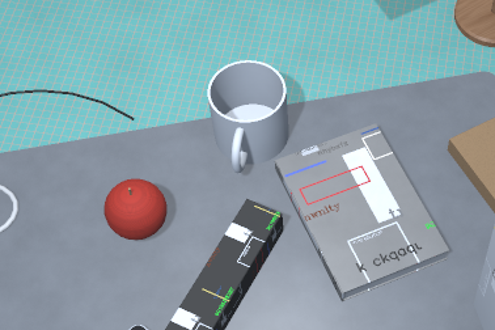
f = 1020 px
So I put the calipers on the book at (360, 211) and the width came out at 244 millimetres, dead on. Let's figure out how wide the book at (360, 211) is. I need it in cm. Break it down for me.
Real size = 24.4 cm (as stated)
There's nothing to calculate: the width is 24.4 cm.
